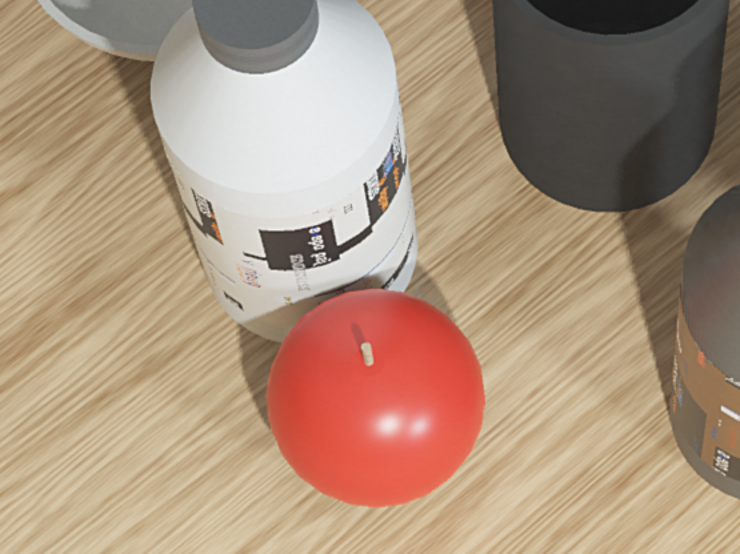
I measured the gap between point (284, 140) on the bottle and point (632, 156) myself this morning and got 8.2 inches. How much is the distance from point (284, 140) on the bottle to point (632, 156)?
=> 8.2 inches
